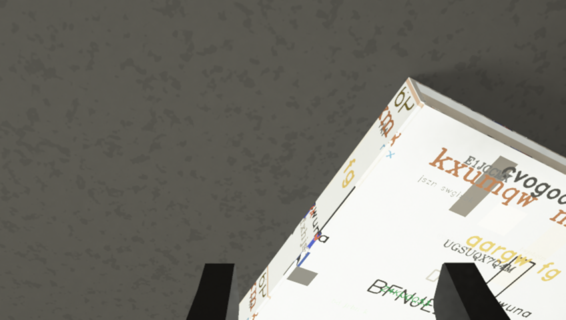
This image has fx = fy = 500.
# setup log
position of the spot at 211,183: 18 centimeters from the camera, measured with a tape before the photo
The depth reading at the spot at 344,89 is 15.9 centimeters.
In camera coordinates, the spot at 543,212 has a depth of 17 centimeters.
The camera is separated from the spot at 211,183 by 18 centimeters.
